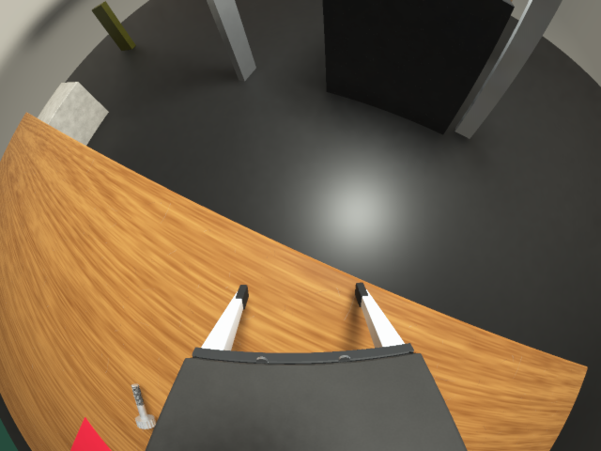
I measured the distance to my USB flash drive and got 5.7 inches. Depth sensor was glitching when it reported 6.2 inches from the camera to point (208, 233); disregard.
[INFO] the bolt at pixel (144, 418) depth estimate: 5.3 inches
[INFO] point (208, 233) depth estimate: 7.3 inches
